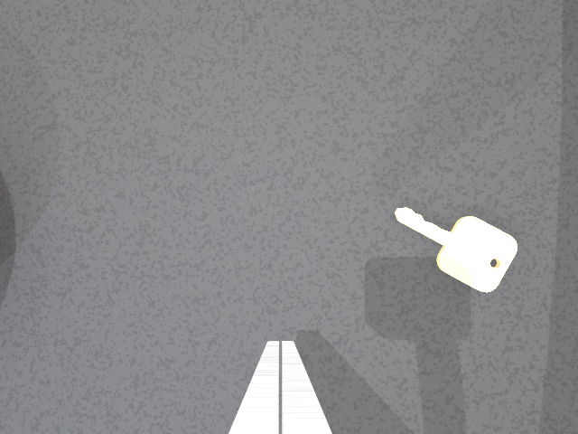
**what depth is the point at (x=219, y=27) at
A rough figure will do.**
The depth of the point at (x=219, y=27) is 18 centimeters.

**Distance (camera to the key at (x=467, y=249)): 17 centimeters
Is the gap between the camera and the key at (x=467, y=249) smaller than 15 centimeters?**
No

